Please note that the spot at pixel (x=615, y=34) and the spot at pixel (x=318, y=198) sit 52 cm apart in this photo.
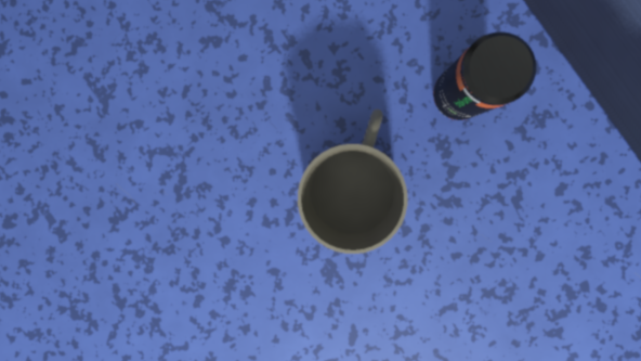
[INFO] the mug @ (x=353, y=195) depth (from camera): 36.8 cm
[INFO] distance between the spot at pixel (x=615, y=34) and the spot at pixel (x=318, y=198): 52 cm
